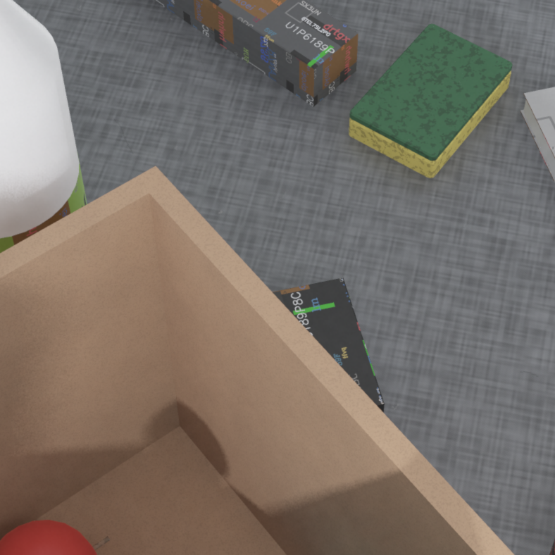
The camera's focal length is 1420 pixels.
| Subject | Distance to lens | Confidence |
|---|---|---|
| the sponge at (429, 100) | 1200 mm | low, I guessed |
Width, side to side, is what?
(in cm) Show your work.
Depth ≈ 95.7 cm
Edges: (391, 66), (470, 132)
Span in pixels = √((470 - 391)² + (132 - 66)²) = 103 px
Actual span = depth × span in pixels / focal length = 95.7 × 103 / 1420 = 6.9 cm
